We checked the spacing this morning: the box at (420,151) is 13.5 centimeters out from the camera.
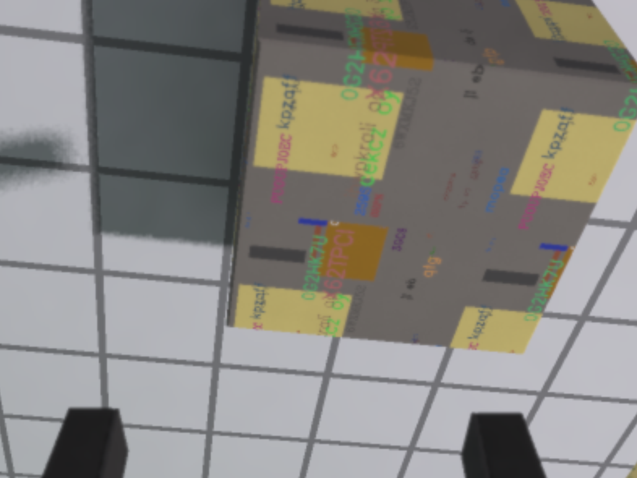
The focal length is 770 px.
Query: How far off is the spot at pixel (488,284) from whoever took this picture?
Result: 15.6 centimeters
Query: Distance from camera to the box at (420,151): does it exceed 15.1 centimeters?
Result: no
